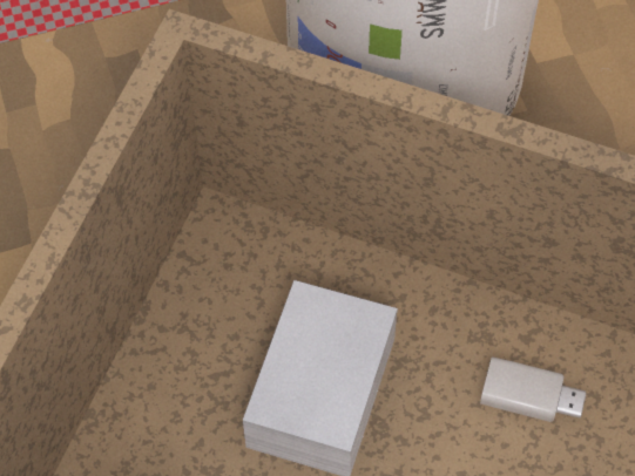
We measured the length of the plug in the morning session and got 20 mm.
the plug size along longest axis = 20 mm.
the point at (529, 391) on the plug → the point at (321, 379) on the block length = 43 mm.
